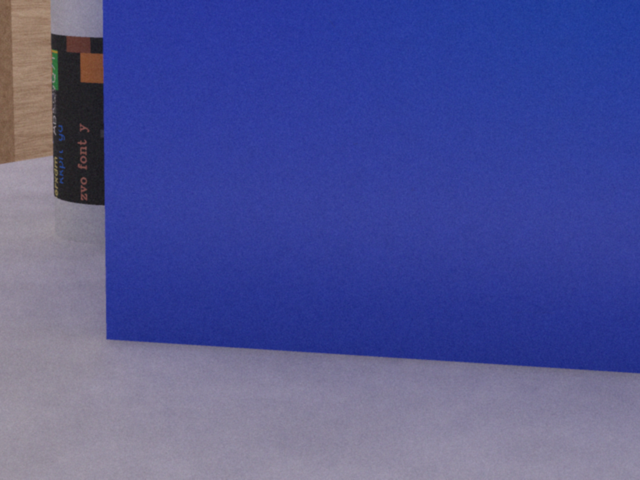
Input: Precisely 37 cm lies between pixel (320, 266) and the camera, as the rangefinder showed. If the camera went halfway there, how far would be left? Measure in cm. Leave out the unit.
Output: 18.5
